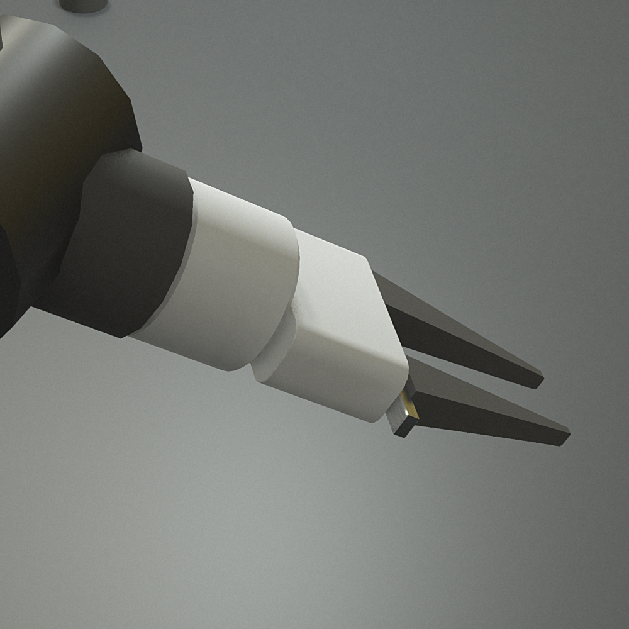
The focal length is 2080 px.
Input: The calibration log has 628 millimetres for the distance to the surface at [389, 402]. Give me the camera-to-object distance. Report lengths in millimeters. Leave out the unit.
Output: 628
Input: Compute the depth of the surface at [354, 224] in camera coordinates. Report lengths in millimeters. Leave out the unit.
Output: 918
